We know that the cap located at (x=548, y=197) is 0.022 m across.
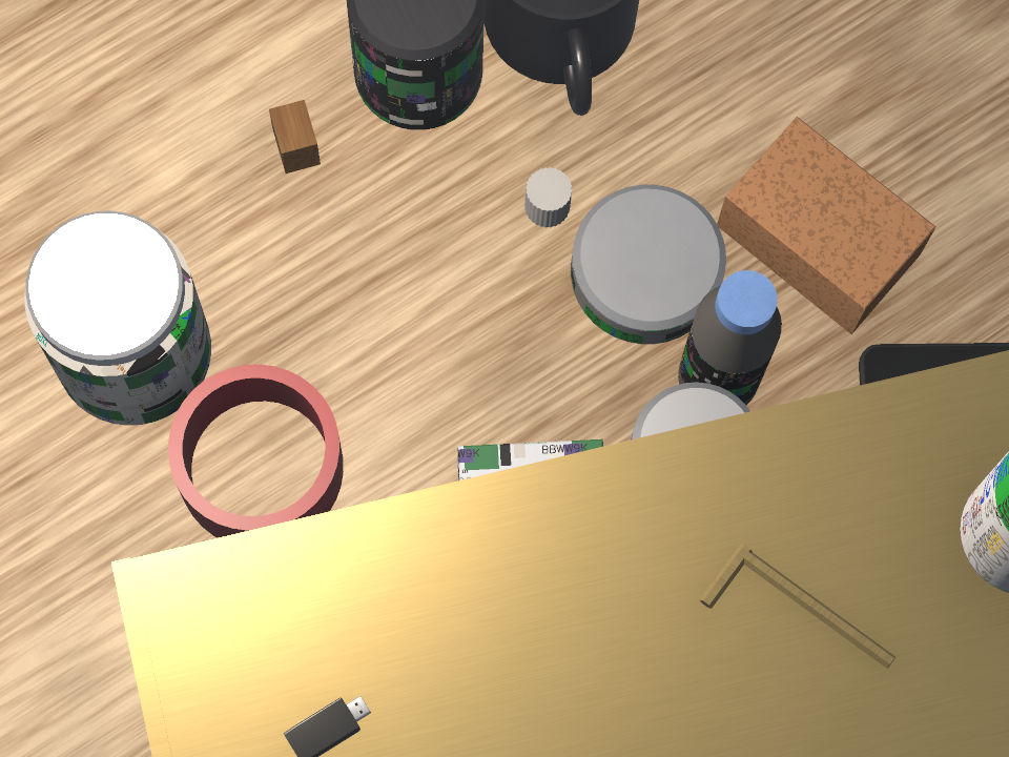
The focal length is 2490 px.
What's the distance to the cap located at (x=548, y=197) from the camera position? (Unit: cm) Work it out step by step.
Physical span ≈ 2.2 cm (as stated)
Opposite edges: (526, 195), (570, 199)
Span in pixels = √((570 − 526)² + (199 − 195)²) = 44 px
Distance = focal length × physical span / span in pixels = 2490 × 2.2 / 44 = 124.5 cm
